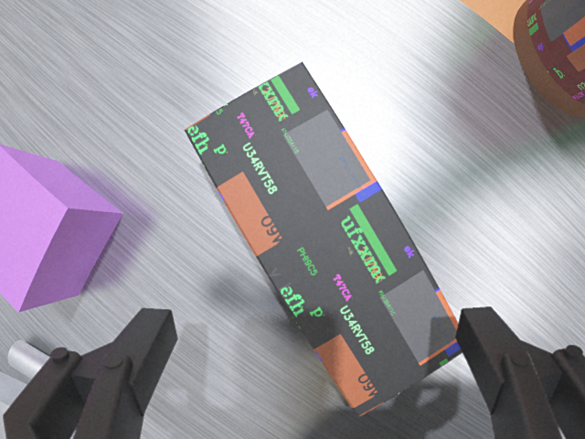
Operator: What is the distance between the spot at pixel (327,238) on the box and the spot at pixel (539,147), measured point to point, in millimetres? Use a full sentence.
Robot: The 3D distance between the spot at pixel (327,238) on the box and the spot at pixel (539,147) comes to 112 mm.
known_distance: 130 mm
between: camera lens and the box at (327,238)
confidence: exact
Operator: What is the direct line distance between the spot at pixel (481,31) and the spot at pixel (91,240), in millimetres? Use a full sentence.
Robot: The direct distance between the spot at pixel (481,31) and the spot at pixel (91,240) works out to 199 mm.
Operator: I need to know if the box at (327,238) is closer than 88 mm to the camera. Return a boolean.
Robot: false
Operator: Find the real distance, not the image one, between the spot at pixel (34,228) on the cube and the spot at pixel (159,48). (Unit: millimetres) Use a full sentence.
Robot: Going straight from the spot at pixel (34,228) on the cube to the spot at pixel (159,48) covers 98 mm.
